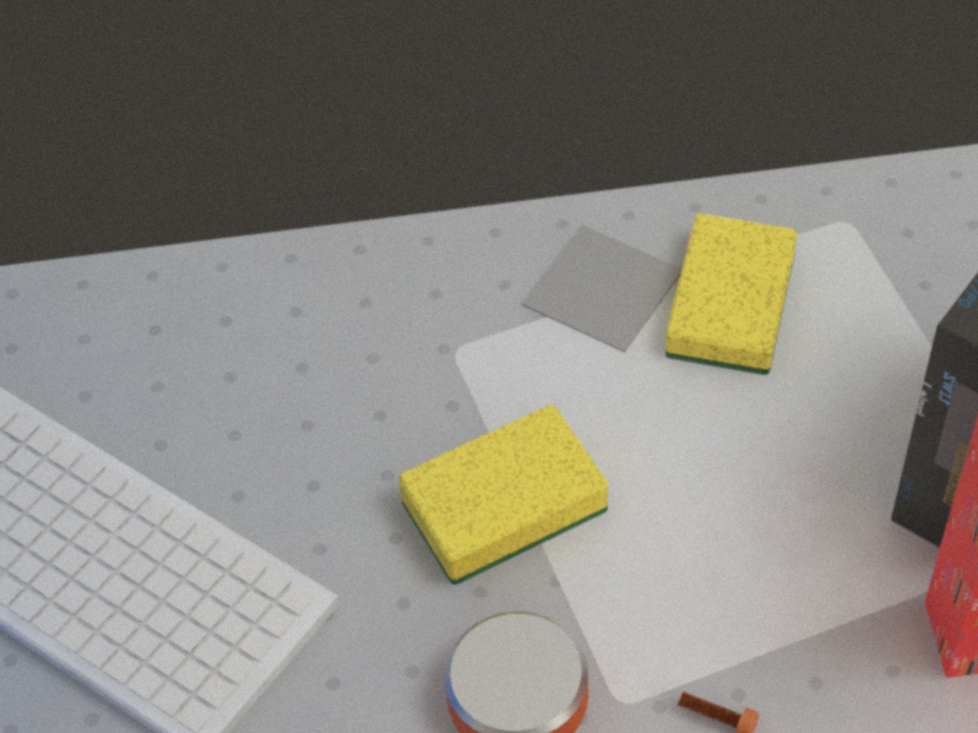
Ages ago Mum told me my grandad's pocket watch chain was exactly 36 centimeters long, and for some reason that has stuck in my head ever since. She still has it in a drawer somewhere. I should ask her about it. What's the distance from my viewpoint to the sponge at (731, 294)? ~128.3 centimeters.
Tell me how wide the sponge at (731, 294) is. ~7.2 centimeters.
